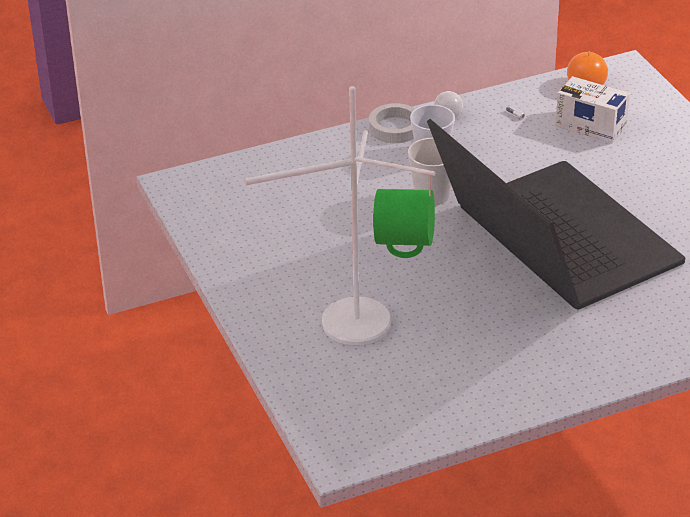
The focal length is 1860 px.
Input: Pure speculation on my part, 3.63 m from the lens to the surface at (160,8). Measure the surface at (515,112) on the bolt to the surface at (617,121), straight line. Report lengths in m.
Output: I get 0.21 m.
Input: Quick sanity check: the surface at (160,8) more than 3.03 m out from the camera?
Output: yes
